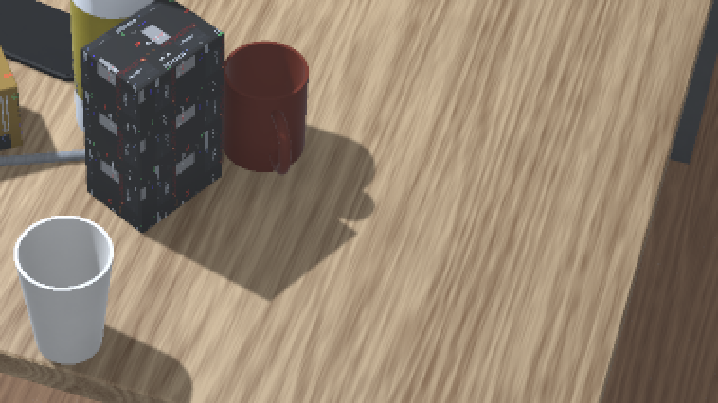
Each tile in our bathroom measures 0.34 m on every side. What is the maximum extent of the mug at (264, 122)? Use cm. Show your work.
Depth ~ 180.0 cm
Edges: (263, 170), (267, 42)
Size in pixels = sqrt((267 - 263)**2 + (170 - 42)**2) = 128 px
Focal length ~ 2090 px
Physical size = depth * size in pixels / focal length = 180.0 * 128 / 2090 = 11.0 cm
